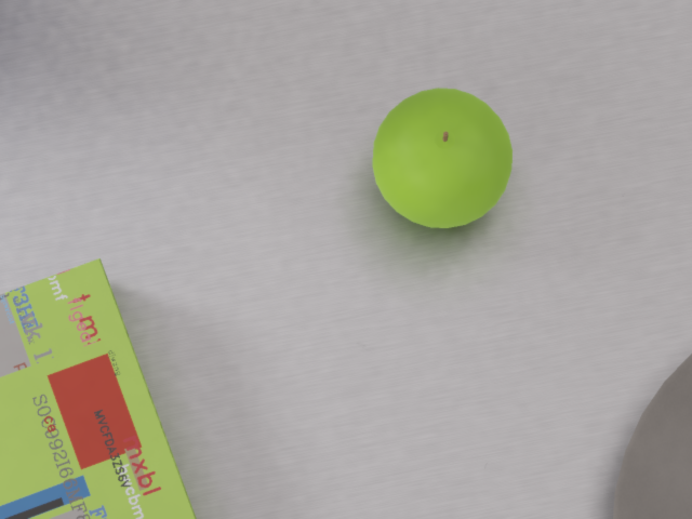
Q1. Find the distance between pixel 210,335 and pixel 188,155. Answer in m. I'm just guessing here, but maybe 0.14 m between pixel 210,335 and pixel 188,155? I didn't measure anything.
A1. About 0.1 m

